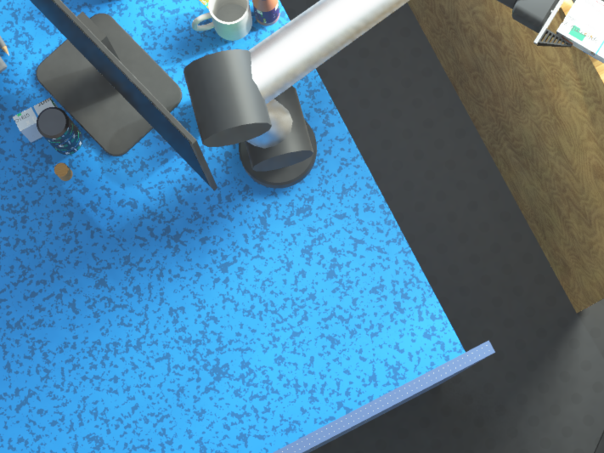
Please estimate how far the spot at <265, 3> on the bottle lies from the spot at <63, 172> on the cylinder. Close to 1.5 ft.
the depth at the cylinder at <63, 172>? I'd estimate 7.5 ft.
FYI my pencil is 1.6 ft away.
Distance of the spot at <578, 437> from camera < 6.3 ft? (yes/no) No.
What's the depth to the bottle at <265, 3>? Looks like 7.5 ft.
